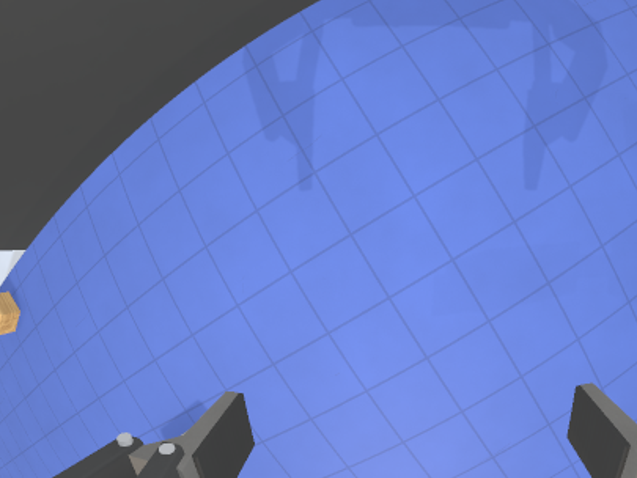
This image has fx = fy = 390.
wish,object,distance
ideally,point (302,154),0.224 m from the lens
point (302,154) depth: 0.227 m
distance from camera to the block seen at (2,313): 0.276 m
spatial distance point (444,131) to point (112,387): 0.306 m
